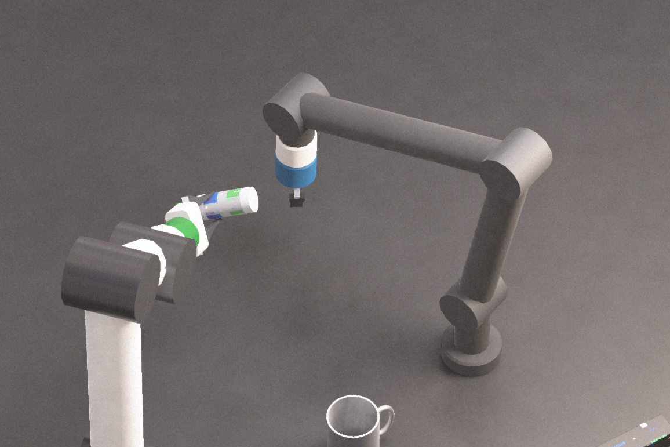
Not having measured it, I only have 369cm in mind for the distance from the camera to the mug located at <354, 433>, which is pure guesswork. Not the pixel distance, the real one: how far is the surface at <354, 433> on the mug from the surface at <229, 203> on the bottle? 45cm
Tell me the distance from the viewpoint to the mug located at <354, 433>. 454cm
